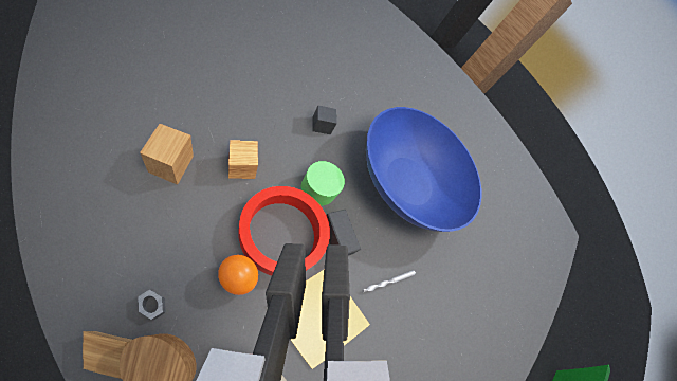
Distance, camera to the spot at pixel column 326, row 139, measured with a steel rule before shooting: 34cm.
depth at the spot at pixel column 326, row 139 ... 34cm.
